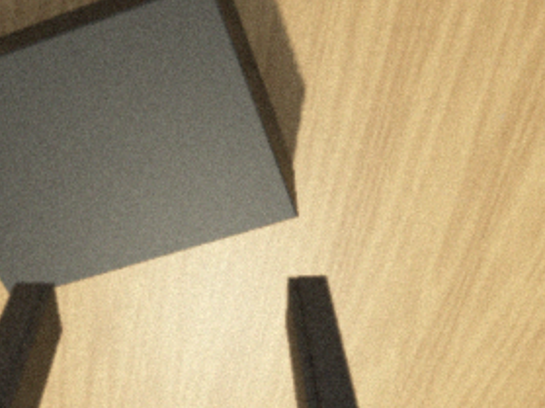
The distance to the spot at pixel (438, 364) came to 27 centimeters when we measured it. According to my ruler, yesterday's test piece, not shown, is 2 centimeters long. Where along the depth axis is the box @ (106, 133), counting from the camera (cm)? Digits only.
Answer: 18
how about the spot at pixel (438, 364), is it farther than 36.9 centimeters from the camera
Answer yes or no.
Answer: No
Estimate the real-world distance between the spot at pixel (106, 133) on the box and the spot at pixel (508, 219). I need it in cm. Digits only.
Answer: 14.3
